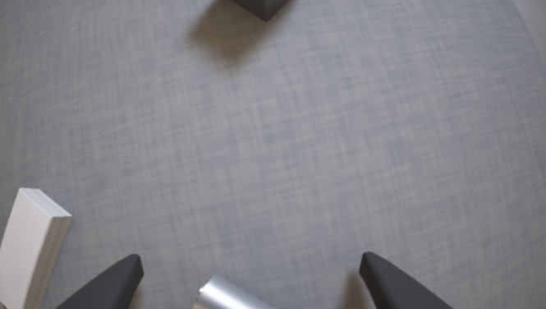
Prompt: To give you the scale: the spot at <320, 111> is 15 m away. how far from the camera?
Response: 15 m can't be right. It looks like about 14.6 cm.

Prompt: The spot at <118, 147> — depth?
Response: about 14.3 cm

